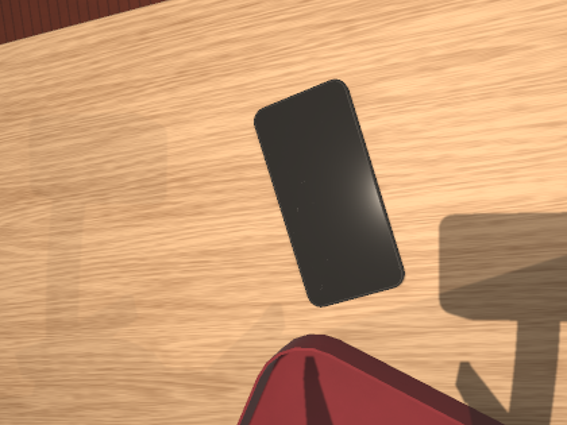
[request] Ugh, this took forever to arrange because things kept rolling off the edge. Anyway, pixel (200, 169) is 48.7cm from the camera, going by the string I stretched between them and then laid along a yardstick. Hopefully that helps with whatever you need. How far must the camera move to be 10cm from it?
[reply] 38.7cm
